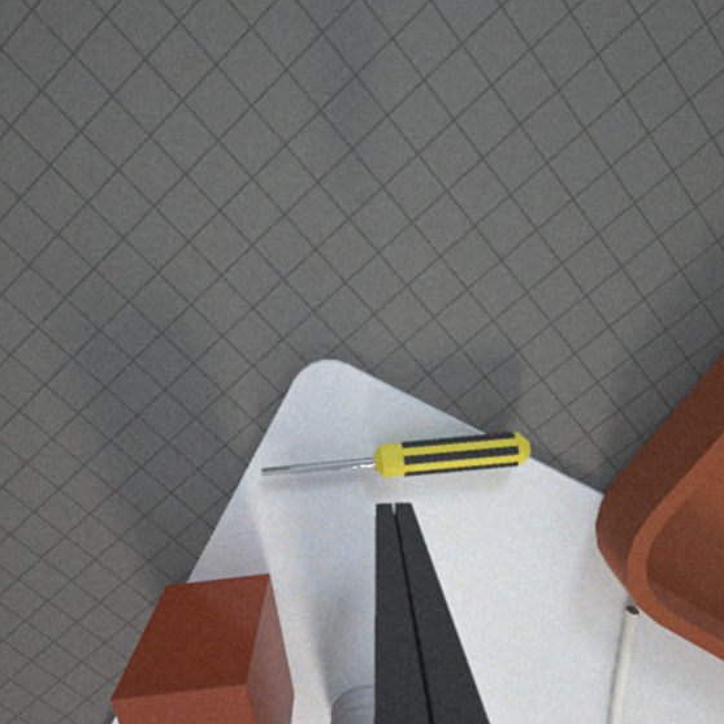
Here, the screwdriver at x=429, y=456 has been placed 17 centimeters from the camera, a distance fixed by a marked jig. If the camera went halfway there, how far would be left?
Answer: 8.5 centimeters.
